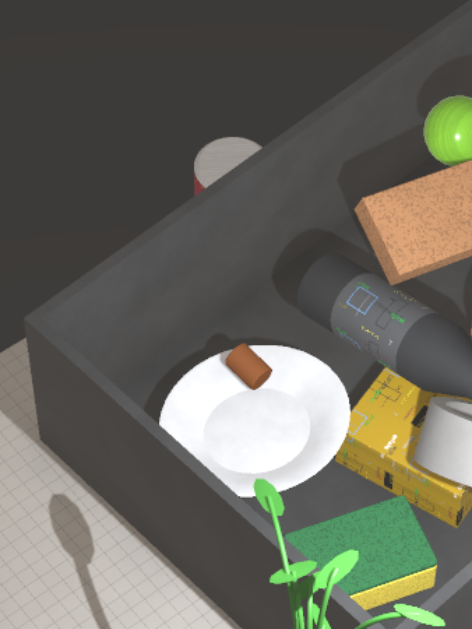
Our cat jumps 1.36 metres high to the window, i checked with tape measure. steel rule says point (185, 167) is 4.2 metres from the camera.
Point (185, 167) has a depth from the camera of 4.2 metres.
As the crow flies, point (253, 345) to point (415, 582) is 0.34 metres.
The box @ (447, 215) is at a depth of 2.47 metres.
